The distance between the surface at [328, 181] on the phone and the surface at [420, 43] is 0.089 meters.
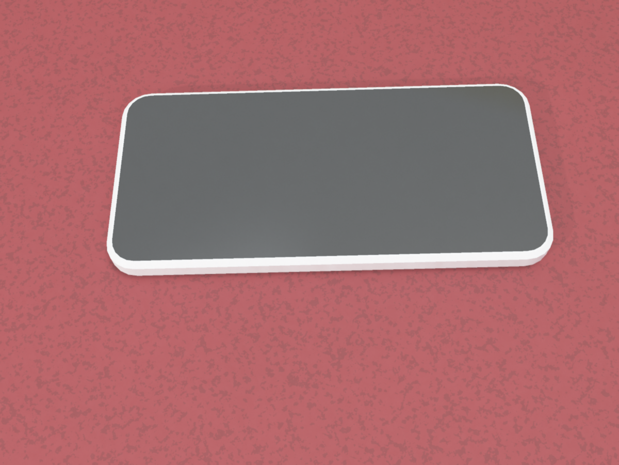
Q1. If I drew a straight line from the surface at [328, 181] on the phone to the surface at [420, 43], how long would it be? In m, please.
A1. 0.089 meters

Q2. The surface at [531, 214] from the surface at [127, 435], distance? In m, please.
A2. approx. 0.167 meters

